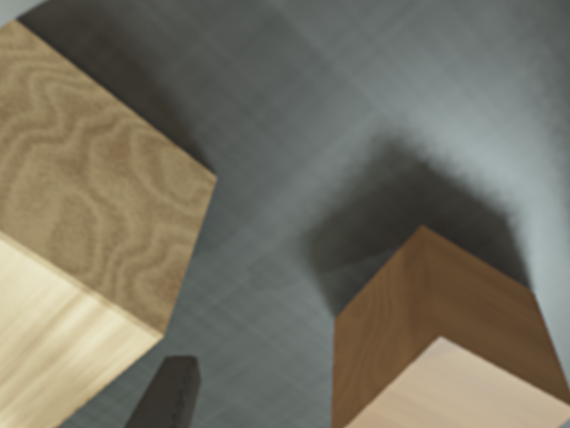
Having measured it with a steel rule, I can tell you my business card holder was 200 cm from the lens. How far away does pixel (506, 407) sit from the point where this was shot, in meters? 0.105 meters
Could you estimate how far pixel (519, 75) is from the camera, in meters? 0.103 meters
